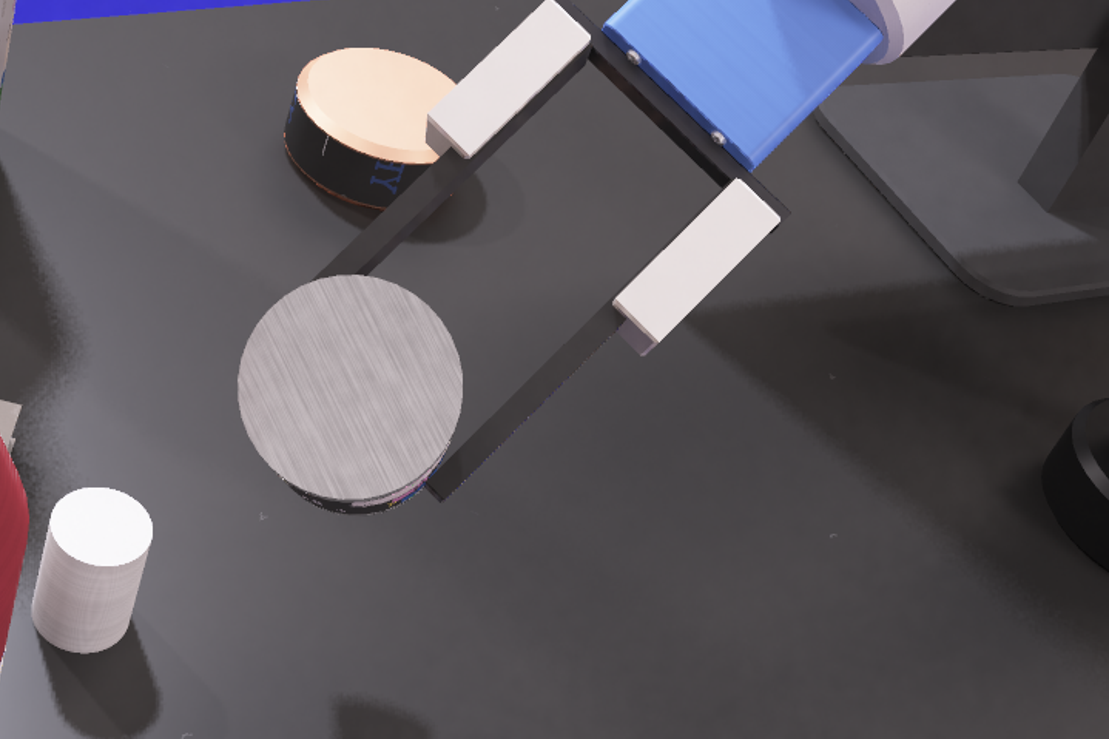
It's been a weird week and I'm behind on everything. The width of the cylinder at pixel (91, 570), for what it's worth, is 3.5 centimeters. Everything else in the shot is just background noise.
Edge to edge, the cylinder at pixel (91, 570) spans 3.5 centimeters.
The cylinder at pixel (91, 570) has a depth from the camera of 63.2 centimeters.
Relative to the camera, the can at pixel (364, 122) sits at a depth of 89.4 centimeters.
